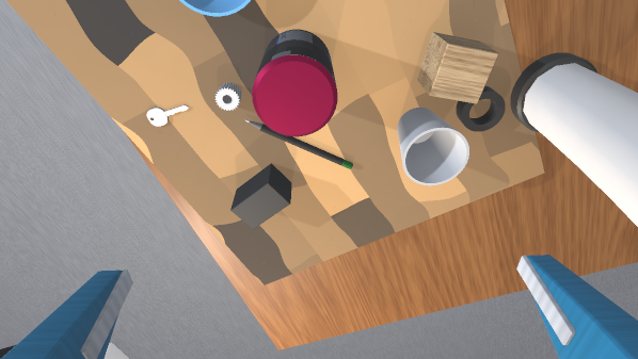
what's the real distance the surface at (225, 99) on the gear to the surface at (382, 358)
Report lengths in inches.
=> Approximately 91.3 in.
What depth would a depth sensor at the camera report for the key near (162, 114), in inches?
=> Looks like 17.3 in.
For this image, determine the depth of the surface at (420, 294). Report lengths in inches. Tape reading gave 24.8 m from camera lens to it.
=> That 24.8 m doesn't fit this picture. I'd estimate 24.8 in.
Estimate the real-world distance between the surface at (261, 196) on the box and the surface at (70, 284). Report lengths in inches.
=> 76.9 in or so.
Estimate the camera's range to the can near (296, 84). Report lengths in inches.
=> About 12.4 in from the camera.
